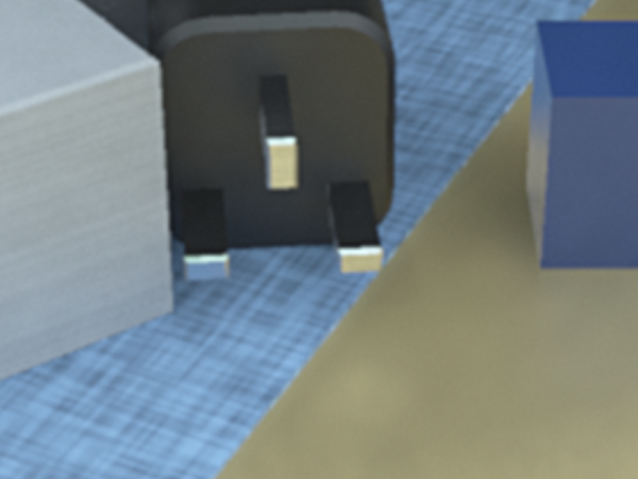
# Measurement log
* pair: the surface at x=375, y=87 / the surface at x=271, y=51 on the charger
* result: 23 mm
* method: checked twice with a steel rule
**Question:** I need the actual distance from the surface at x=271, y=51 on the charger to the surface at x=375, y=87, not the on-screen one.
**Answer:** 23 mm.

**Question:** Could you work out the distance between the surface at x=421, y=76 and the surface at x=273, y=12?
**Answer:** 98 mm.

